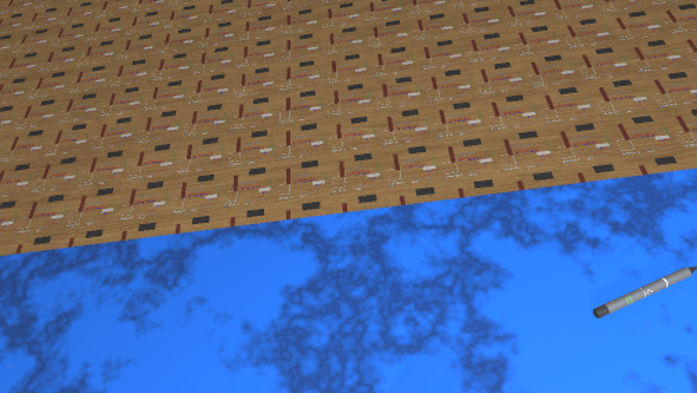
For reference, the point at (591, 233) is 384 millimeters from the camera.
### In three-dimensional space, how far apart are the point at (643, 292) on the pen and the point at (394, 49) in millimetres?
1267

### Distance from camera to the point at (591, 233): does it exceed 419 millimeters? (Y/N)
N

